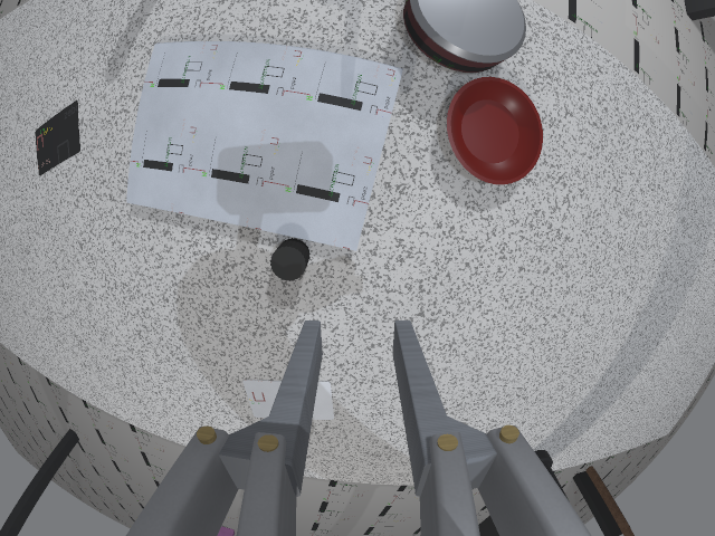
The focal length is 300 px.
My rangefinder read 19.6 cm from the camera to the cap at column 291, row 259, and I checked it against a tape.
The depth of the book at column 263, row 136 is 18.1 cm.
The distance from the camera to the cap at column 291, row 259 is 19.6 cm.
